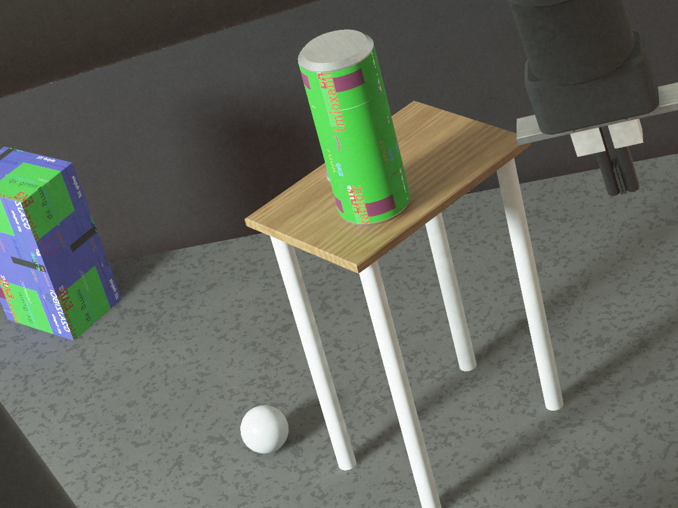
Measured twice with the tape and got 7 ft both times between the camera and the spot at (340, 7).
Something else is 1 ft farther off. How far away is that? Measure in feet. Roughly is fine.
8
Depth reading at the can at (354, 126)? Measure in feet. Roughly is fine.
5
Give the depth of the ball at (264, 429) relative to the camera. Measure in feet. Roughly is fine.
6
